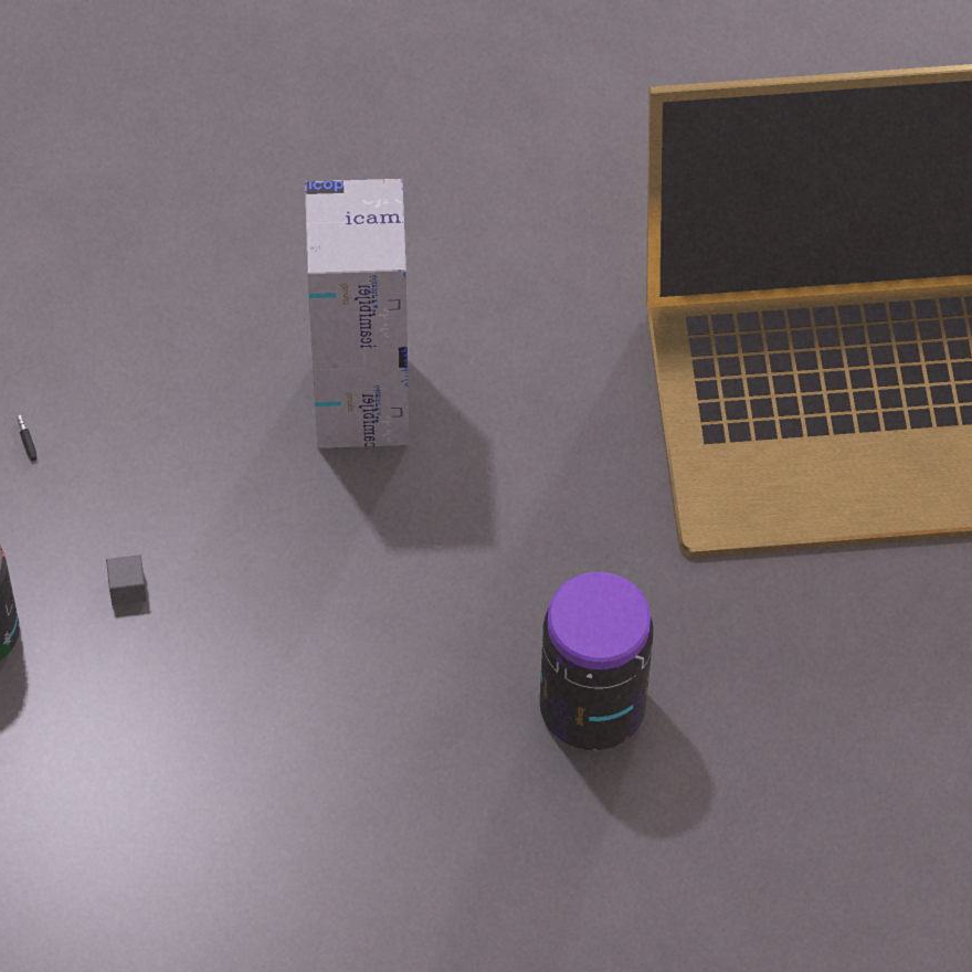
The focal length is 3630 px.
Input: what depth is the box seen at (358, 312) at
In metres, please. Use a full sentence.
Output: The range from the camera to the box seen at (358, 312) is 2.5 m.
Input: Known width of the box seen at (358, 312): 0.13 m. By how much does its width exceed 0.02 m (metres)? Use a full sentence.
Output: That comes to 0.11 m.
